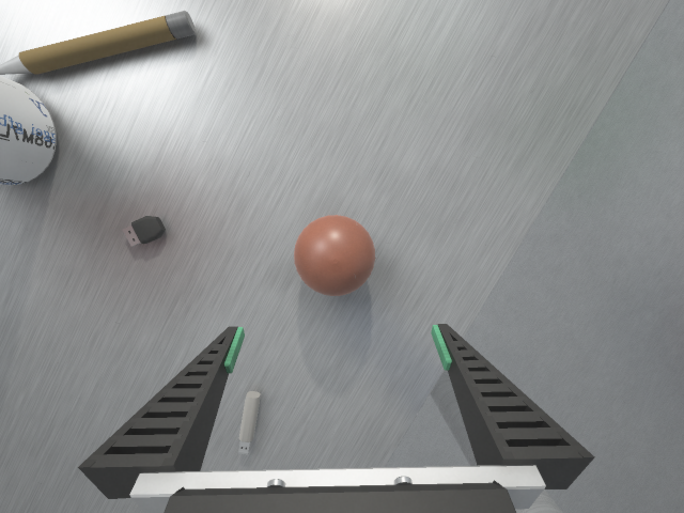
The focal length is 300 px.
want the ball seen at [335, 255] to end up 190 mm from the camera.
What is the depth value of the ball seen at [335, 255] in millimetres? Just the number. 185
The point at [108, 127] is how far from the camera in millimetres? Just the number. 224
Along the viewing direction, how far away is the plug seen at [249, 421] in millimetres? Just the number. 246
